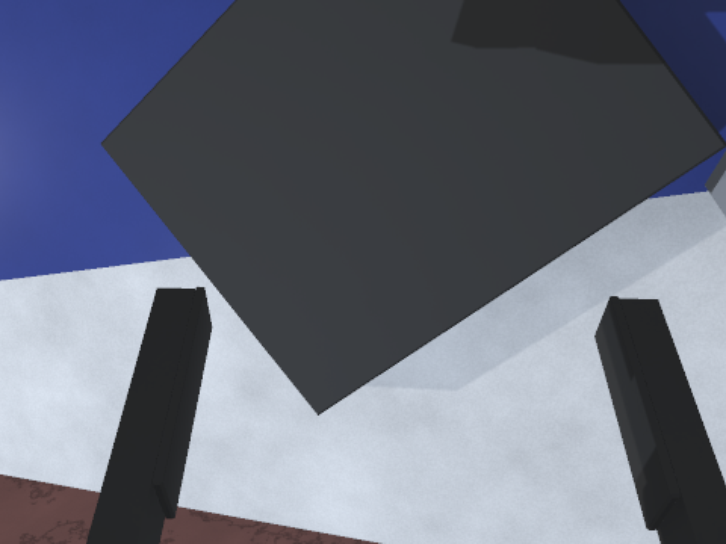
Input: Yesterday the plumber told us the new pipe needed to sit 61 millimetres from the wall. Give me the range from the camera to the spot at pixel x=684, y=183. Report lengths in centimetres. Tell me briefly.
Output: 21.8 cm.
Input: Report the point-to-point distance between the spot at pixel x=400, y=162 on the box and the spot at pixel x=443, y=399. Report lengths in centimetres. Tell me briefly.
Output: Roughly 9.3 cm in a straight line.
